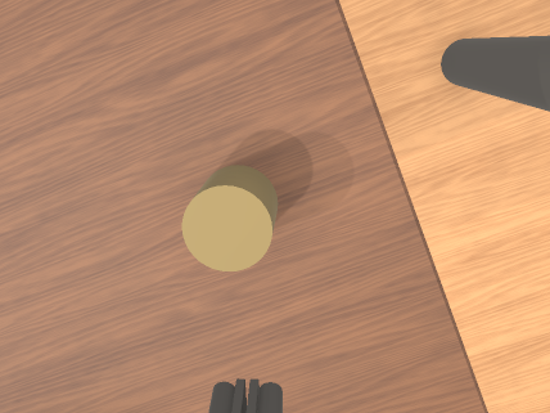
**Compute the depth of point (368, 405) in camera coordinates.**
325 millimeters.

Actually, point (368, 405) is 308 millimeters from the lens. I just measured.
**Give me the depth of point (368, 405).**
308 millimeters.

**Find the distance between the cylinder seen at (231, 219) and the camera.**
237 millimeters.

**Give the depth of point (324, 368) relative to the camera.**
303 millimeters.

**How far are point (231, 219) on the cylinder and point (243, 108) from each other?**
60 millimeters.

